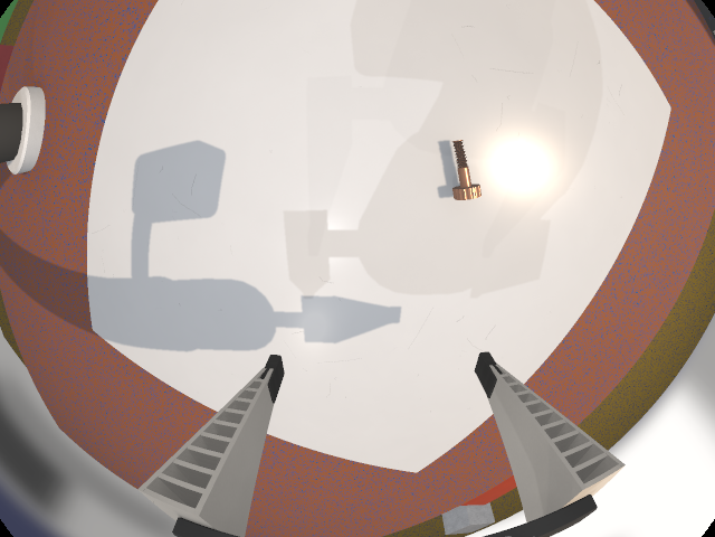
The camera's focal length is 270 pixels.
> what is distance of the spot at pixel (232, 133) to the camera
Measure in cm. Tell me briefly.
The camera is 12.1 cm from the spot at pixel (232, 133).
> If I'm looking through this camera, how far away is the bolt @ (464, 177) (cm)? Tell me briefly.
Close to 12 cm.
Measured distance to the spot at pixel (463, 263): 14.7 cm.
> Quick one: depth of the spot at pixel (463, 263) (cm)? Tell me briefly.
Depth: 14.7 cm.
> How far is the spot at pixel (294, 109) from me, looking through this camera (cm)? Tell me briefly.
That's 11.7 cm.
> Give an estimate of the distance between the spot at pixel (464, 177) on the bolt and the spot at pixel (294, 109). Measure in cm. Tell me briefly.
It comes to 9.1 cm.
